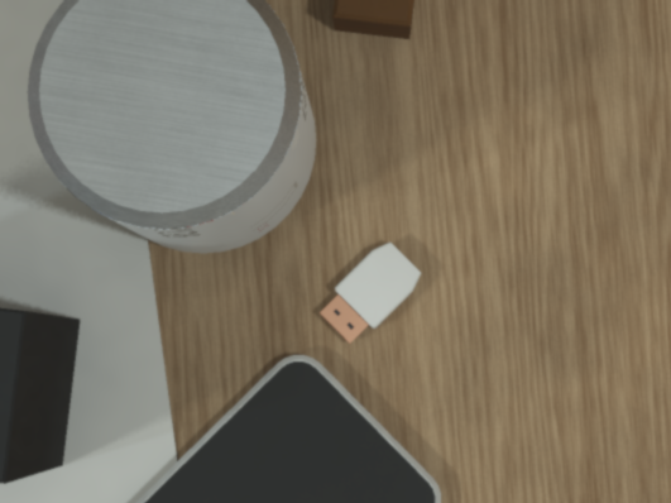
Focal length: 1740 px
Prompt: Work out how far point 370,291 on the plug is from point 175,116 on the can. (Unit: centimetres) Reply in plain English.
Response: They're about 12.2 cm apart.

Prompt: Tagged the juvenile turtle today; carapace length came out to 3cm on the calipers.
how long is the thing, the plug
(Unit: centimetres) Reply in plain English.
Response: 3.3 cm, roughly.

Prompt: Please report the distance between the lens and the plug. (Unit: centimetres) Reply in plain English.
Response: It's roughly 56.7 cm from the lens.

